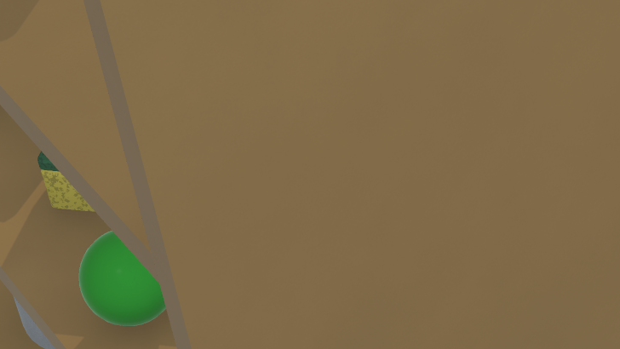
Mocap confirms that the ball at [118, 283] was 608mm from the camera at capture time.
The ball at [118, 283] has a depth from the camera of 608mm.
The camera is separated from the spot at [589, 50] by 512mm.
